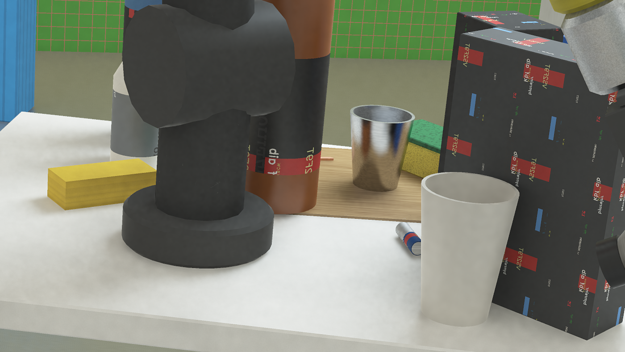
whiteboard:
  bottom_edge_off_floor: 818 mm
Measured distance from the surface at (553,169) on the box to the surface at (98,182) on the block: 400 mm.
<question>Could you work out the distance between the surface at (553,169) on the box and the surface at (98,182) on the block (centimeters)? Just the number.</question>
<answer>40</answer>
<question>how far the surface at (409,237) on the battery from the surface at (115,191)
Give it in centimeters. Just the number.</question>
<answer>25.7</answer>
